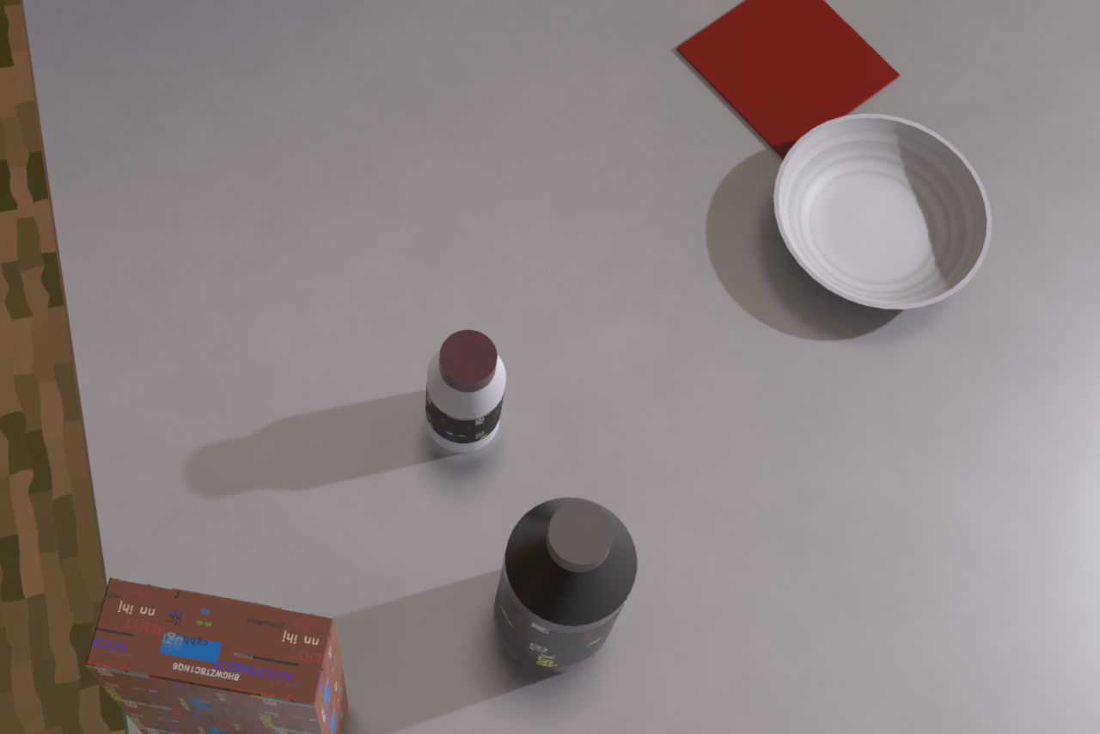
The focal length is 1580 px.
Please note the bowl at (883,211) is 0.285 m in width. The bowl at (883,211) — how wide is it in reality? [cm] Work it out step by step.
Real size = 28.5 cm (as stated)
There's nothing to calculate: the width is 28.5 cm.
